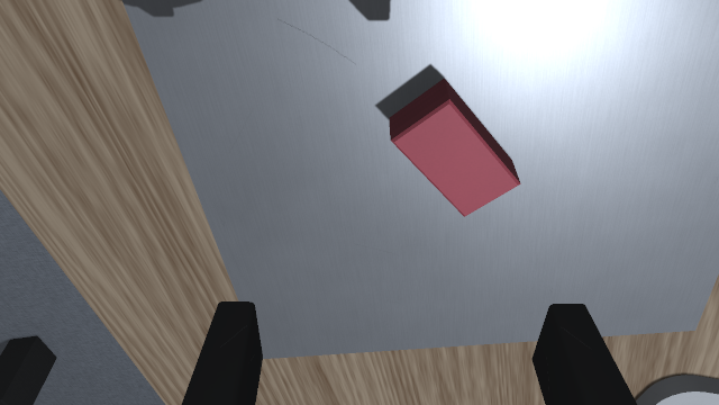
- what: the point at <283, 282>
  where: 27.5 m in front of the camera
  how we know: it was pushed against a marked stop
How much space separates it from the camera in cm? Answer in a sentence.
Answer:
It looks closer to 27.5 centimeters, so I'd double-check that 27.5 m.
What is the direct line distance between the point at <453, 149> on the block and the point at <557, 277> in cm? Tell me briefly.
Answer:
Just about 10.8 centimeters.
